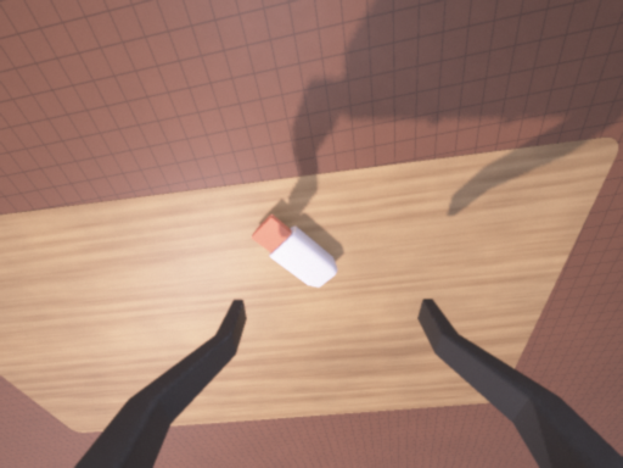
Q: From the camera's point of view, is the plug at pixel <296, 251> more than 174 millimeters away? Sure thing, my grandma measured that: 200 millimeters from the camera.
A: Yes
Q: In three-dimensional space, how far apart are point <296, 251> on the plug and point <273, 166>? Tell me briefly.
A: Straight line: 68 millimeters.
